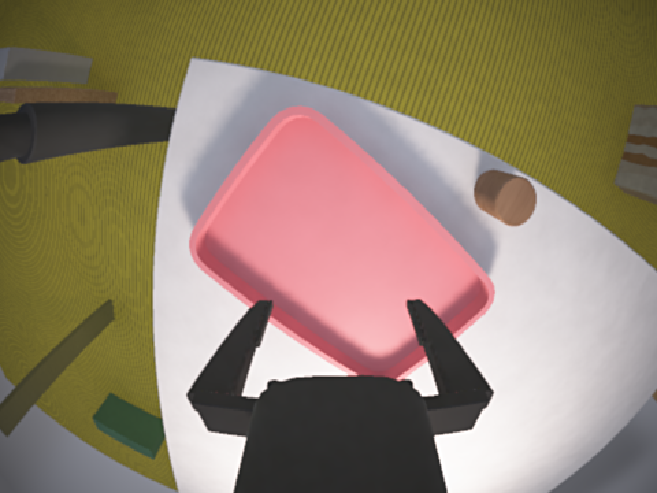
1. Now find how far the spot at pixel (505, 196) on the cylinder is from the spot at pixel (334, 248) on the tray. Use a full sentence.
The Euclidean distance from the spot at pixel (334, 248) on the tray to the spot at pixel (505, 196) on the cylinder measures 0.165 m.
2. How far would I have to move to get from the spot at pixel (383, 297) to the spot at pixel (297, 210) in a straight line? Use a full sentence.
As the crow flies, the spot at pixel (383, 297) to the spot at pixel (297, 210) is 0.127 m.
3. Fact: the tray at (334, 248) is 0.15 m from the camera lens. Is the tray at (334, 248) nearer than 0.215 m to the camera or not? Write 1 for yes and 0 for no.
1
